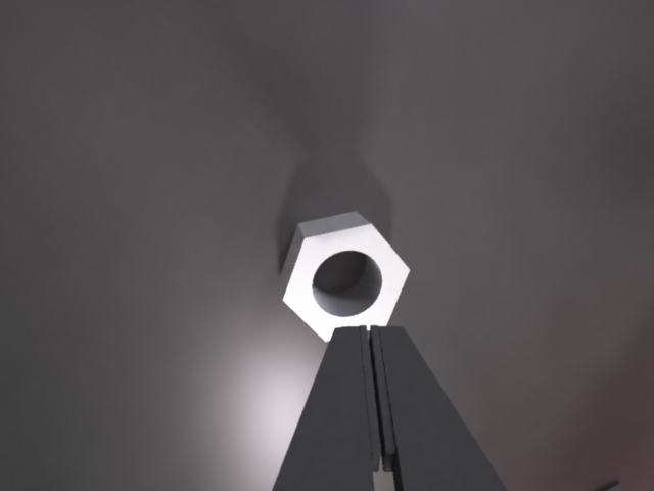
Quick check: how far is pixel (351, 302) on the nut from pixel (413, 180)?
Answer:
5.1 cm.
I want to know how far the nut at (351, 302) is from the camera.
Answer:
14.2 cm.
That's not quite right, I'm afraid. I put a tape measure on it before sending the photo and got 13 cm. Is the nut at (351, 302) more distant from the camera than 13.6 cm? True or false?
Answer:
False.
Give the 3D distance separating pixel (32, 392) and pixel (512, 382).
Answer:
18.5 cm.
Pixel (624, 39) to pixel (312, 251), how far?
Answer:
12.9 cm.
